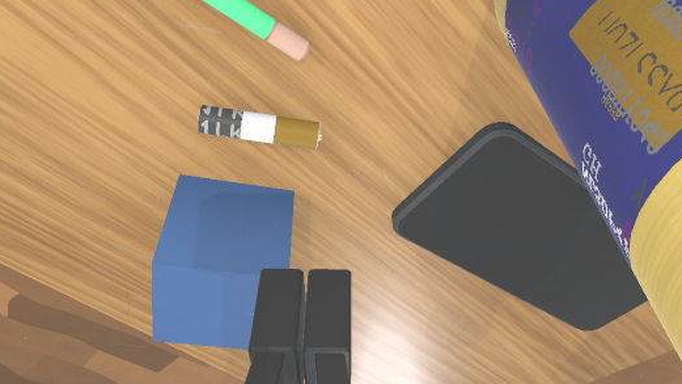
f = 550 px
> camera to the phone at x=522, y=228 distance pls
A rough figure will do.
24 cm
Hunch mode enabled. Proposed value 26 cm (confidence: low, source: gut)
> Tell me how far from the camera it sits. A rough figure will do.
24 cm
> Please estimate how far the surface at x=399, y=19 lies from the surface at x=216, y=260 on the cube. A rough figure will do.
11 cm
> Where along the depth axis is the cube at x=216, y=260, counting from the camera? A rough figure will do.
20 cm
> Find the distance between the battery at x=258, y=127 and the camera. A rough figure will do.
20 cm
